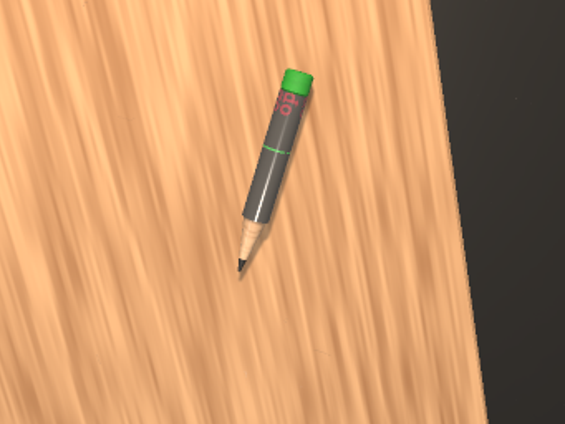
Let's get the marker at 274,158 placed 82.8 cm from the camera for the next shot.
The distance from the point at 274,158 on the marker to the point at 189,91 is 5.1 cm.
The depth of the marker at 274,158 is 32.8 cm.
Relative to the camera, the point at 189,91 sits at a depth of 33.1 cm.
